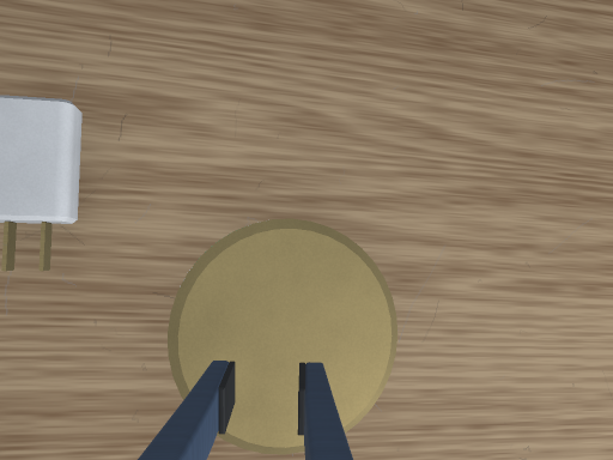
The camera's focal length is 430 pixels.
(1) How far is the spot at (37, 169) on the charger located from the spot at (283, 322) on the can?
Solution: 4.2 inches
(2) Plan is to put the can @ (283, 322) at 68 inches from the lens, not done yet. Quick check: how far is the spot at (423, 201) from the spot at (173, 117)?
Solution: 4.7 inches
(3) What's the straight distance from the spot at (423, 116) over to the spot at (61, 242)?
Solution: 6.7 inches
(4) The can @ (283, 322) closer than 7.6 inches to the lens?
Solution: yes
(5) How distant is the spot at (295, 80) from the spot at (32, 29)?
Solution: 4.4 inches
